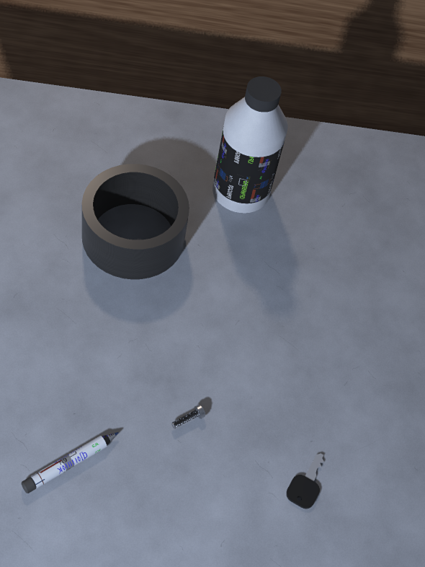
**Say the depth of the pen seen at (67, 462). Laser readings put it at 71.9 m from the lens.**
It looks closer to 71.9 centimetres, so I'd double-check that 71.9 m.

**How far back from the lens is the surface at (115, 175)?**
~83.1 centimetres

